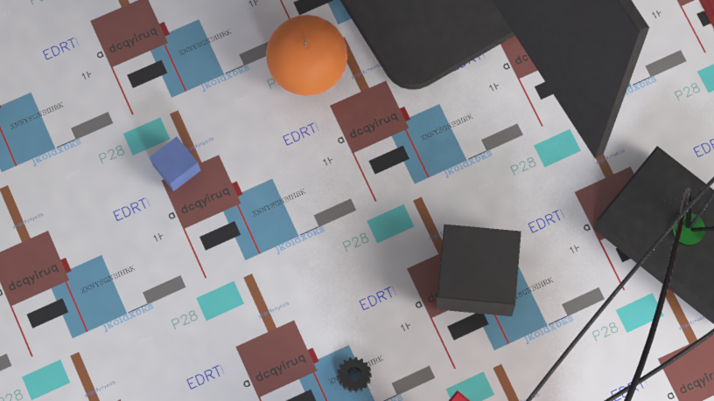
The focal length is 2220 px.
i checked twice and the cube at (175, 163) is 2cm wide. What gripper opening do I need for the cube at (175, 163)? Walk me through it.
Actual size ≈ 2.0 cm (given)
There's nothing to calculate: the width is 2.0 cm.
